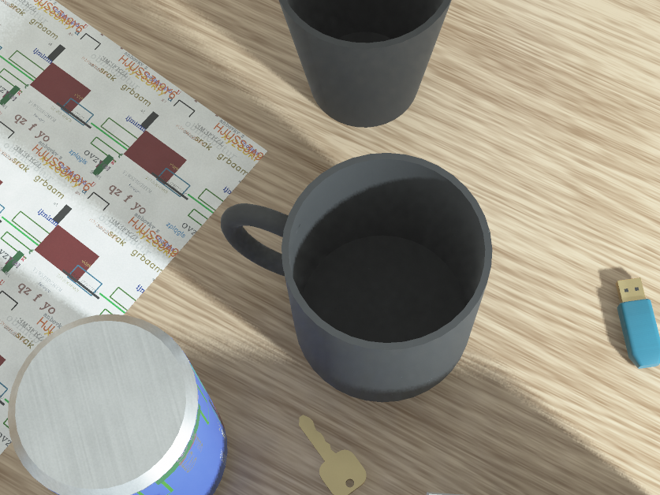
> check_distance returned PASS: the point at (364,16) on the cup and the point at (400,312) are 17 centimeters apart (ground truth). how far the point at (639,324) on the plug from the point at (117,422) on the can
27 centimeters.
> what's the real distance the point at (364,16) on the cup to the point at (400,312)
17 centimeters.
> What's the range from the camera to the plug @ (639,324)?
55 centimeters.
